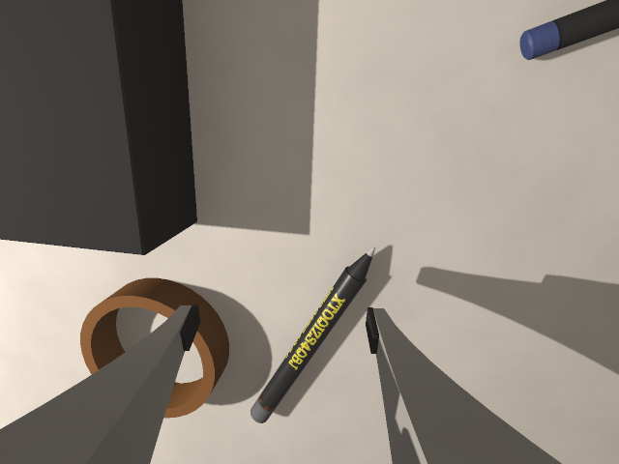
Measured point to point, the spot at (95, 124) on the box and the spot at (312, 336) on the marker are 153 mm apart.
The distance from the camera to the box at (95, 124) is 149 mm.
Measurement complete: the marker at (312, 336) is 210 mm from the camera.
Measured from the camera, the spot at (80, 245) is 168 mm away.
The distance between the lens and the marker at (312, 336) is 210 mm.
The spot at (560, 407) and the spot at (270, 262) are 190 mm apart.
